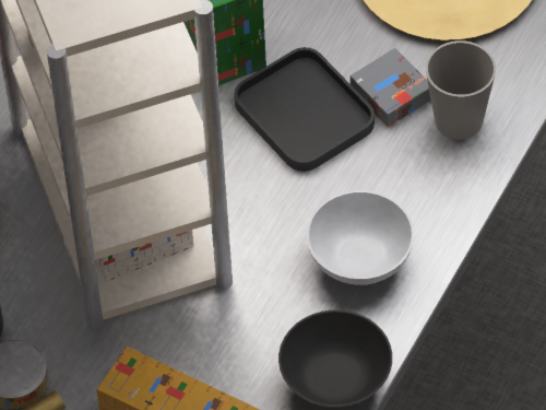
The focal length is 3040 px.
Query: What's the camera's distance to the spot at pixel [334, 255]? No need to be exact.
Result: 13 feet
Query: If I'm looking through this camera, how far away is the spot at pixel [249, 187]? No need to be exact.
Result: 13 feet
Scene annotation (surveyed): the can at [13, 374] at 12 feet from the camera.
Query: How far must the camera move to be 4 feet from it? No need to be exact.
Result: 8 feet
